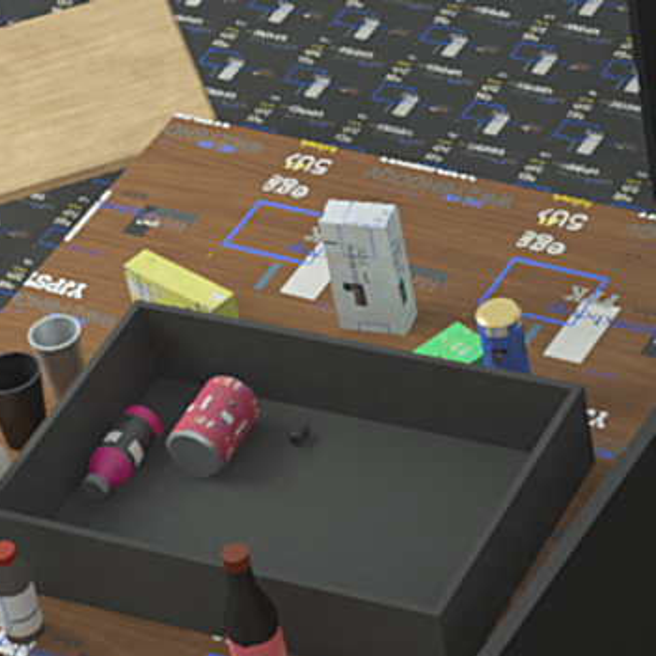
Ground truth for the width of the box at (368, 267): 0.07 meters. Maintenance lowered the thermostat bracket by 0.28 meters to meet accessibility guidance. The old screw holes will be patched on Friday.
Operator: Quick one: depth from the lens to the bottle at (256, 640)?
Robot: The depth at the bottle at (256, 640) is 3.11 meters.
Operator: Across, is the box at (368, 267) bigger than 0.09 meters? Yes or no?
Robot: No
